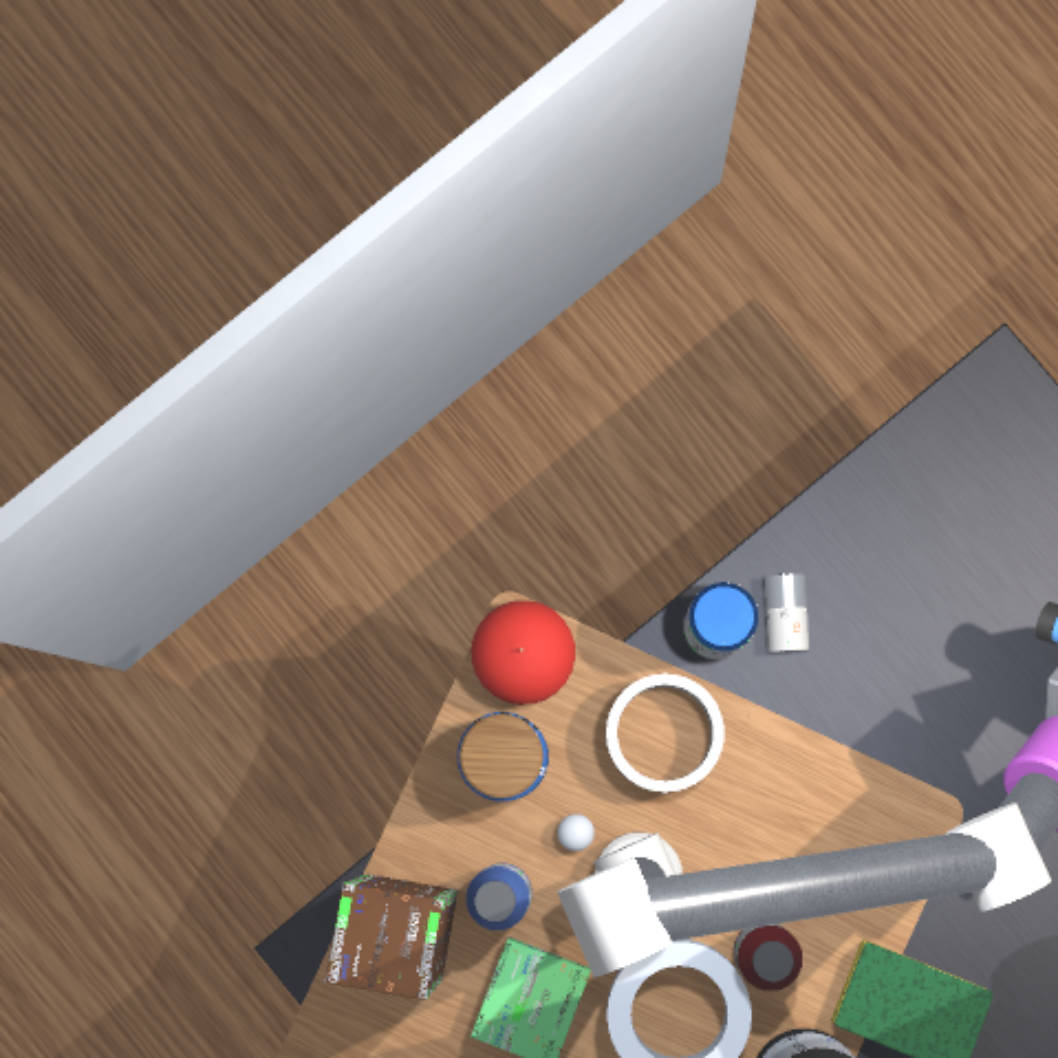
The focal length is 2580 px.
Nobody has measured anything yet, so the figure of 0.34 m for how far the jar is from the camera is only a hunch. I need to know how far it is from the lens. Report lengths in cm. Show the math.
True size ≈ 6.7 cm
Opposite edges: (471, 788), (533, 726)
Apparent size = sqrt((533 - 471)^2 + (788 - 726)^2) = 88 px
Depth = focal length * true size / apparent size = 2580 * 6.7 / 88 = 196.4 cm
